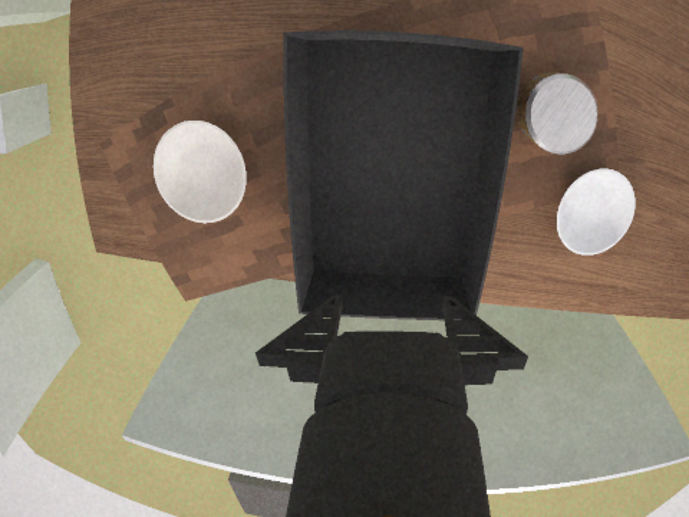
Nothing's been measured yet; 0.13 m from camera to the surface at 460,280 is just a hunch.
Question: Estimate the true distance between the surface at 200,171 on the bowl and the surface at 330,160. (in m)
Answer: 0.158 m.

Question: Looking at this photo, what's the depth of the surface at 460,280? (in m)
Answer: 0.438 m.

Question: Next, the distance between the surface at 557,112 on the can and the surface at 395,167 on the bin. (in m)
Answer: 0.18 m.

